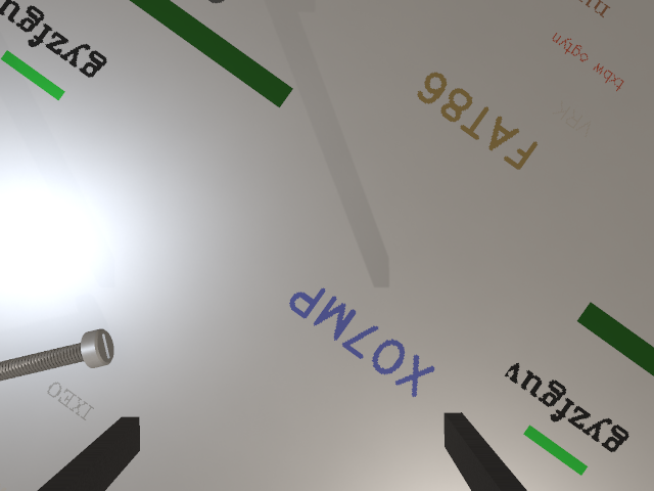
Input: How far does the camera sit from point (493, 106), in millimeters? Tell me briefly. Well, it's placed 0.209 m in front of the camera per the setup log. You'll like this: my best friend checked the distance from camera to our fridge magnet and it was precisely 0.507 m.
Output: The distance from the camera to point (493, 106) is 209 mm.
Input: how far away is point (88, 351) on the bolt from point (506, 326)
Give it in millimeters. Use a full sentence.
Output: A straight line from point (88, 351) on the bolt to point (506, 326) would be 173 mm long.
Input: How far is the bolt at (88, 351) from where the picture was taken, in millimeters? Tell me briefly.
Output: The bolt at (88, 351) is at a depth of 192 mm.
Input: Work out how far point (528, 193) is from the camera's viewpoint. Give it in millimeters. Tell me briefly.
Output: The camera is separated from point (528, 193) by 209 mm.
